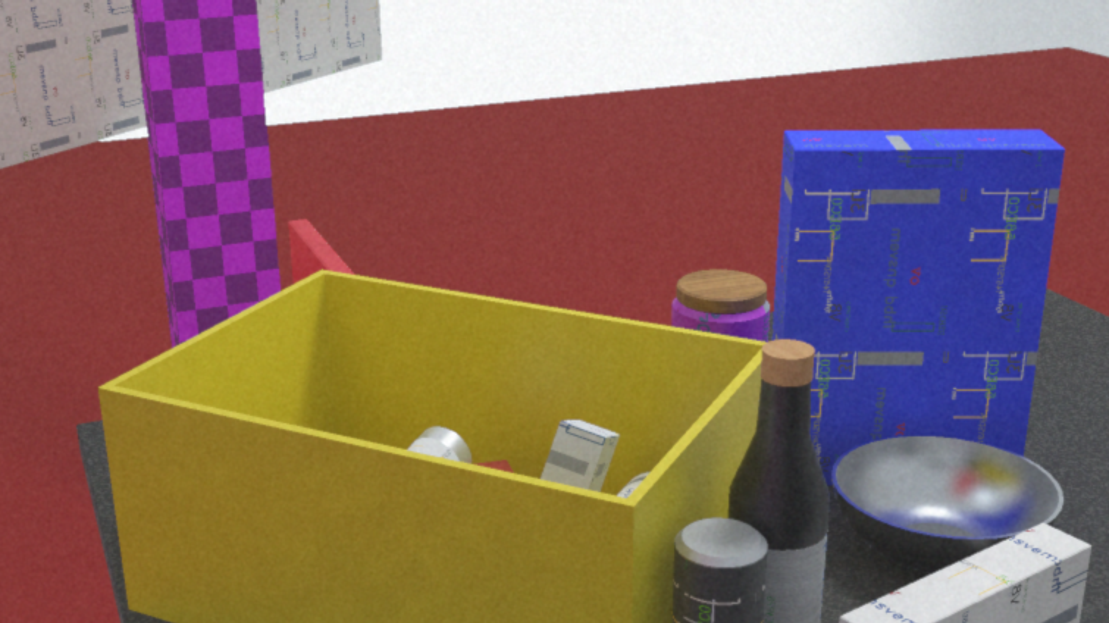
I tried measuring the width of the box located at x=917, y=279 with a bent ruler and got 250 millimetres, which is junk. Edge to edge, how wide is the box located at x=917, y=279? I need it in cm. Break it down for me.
Distance ~ 110.4 cm
Edge pixels: (774, 297), (1041, 313)
Span in the image = sqrt((1041 - 774)**2 + (313 - 297)**2) = 267 px
Focal length ~ 1420 px
Physical span = distance * span in the image / focal length = 110.4 * 267 / 1420 = 20.8 cm
